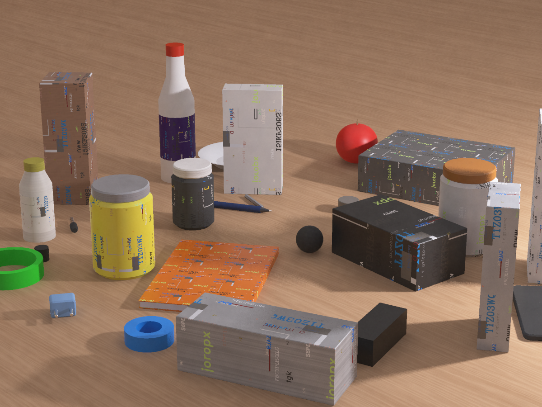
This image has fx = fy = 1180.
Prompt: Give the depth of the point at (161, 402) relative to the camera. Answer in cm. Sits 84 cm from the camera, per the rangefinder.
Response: The answer is 84 cm.

